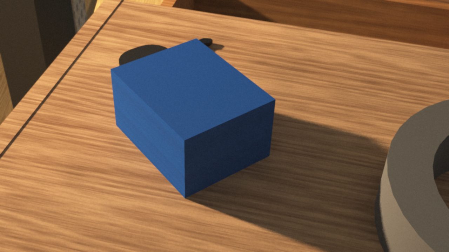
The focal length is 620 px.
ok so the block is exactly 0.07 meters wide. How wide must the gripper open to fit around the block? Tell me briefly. 0.07 meters wide.
